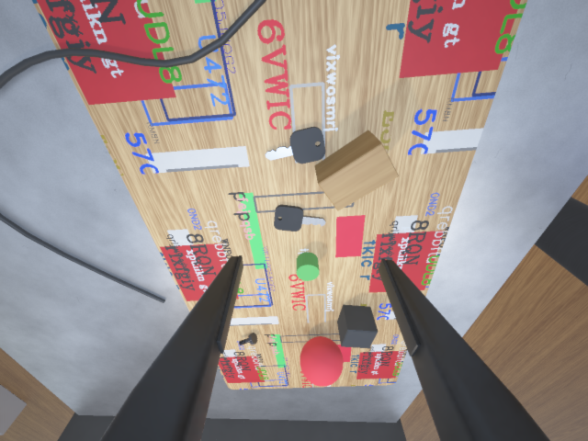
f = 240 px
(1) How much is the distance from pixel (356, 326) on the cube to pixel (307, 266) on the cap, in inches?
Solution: 4
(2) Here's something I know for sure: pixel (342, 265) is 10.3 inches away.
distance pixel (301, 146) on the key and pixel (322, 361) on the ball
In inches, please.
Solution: 9.9
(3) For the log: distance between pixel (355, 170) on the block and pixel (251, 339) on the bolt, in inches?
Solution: 10.5
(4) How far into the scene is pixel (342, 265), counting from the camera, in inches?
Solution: 10.3
